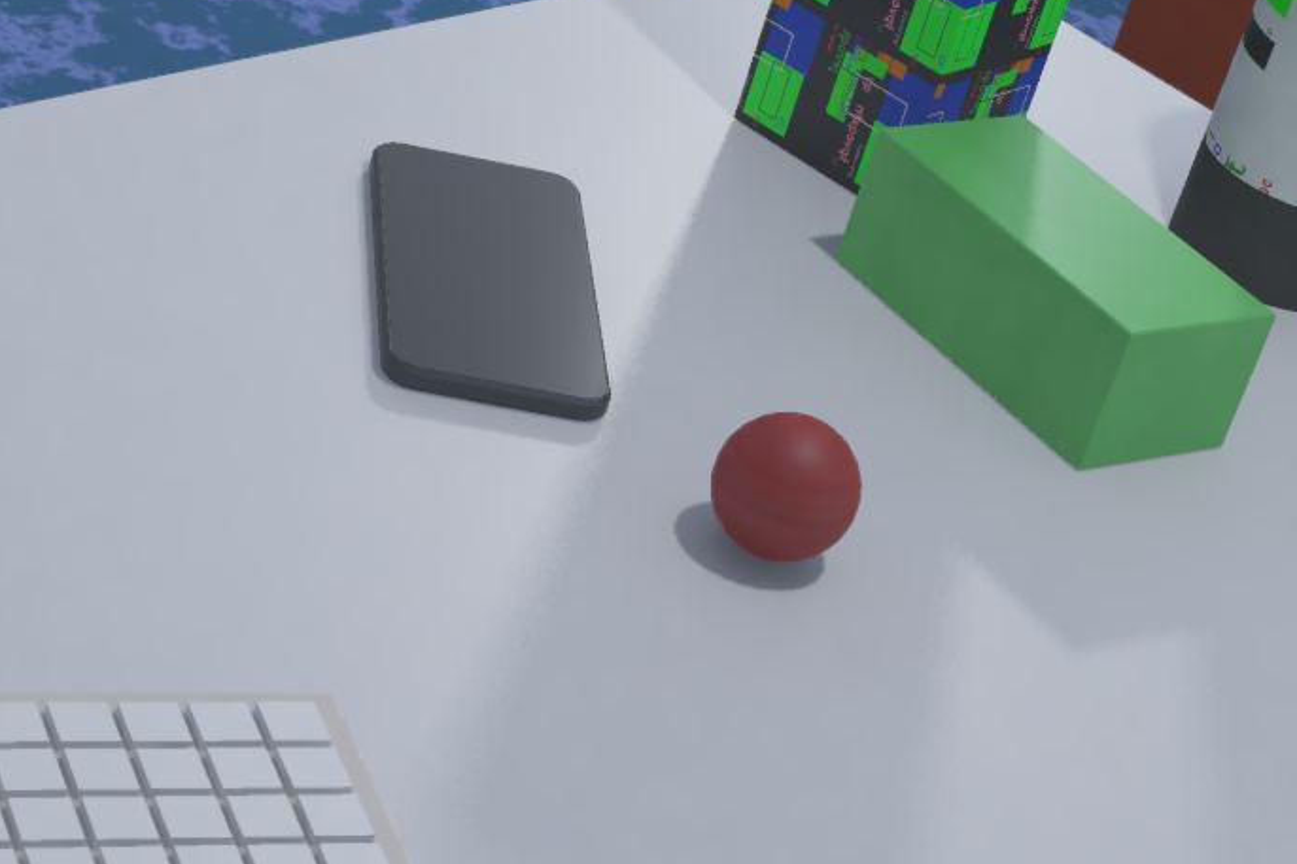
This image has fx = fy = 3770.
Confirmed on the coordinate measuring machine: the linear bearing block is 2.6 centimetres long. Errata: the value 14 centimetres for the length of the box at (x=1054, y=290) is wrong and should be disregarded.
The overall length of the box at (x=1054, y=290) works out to 15.1 centimetres.
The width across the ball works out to 4.4 centimetres.
